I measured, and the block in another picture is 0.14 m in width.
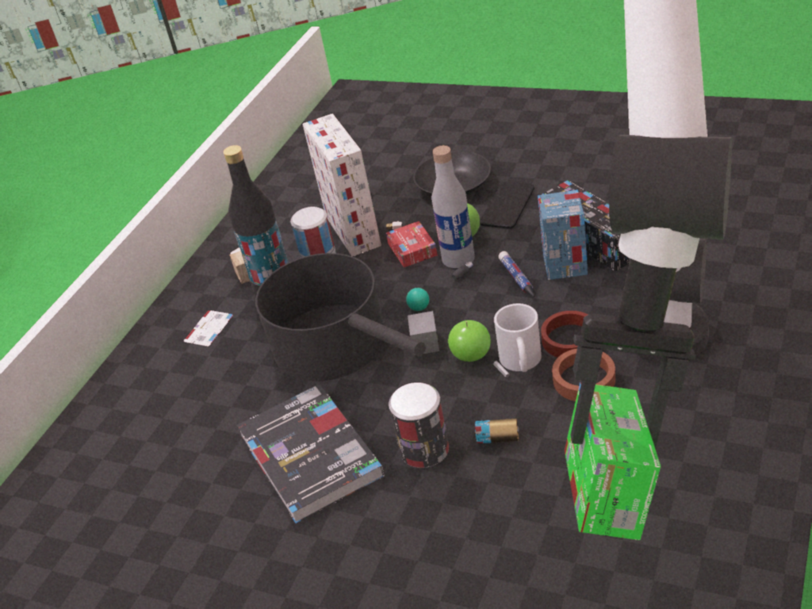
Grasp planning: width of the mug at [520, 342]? 0.07 m
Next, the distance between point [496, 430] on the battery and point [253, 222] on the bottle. 0.57 m
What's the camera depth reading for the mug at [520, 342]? 1.61 m
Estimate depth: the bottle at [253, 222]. 1.79 m
